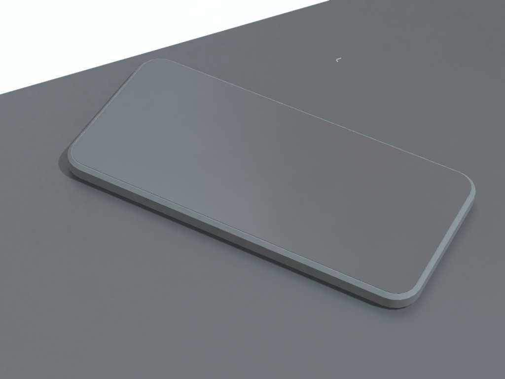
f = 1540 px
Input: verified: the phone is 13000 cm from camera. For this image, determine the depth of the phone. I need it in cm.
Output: It looks closer to 64.2 cm, so I'd double-check that 13000 cm.
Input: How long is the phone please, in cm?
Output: ~16.1 cm
